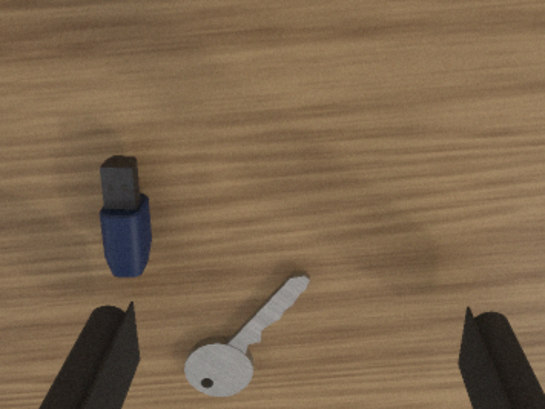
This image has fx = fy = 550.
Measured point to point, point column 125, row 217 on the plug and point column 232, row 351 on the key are 57 mm apart.
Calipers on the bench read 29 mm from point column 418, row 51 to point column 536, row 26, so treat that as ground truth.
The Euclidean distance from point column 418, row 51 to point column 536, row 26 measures 29 mm.
